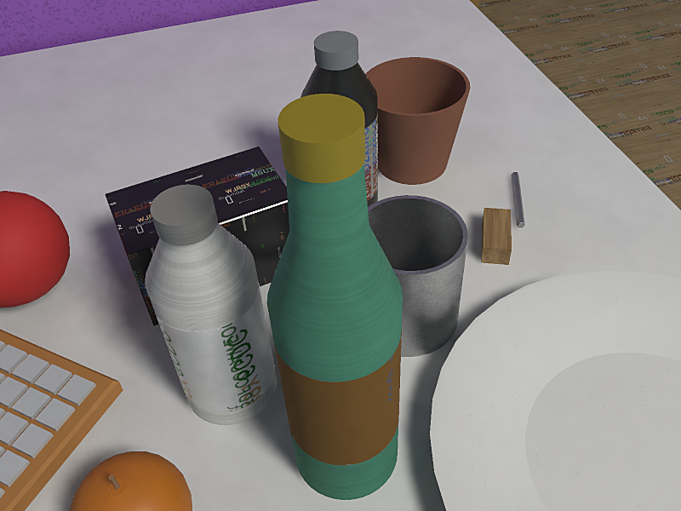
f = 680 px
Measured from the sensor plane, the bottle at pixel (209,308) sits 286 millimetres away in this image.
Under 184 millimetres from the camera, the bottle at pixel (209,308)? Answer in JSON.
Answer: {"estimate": false}
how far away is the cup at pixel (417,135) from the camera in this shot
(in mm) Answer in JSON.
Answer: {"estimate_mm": 438}
